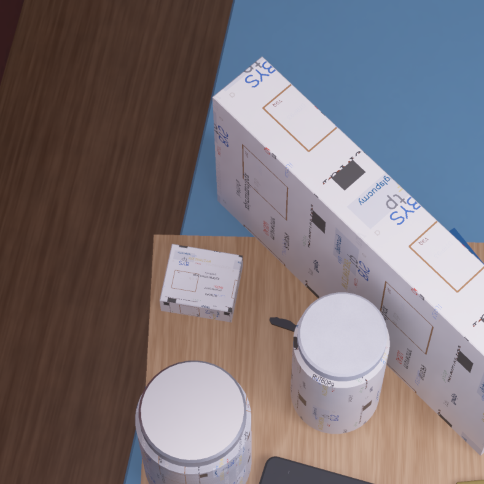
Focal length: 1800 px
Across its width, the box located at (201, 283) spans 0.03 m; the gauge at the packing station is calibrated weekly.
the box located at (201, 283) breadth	0.03 m
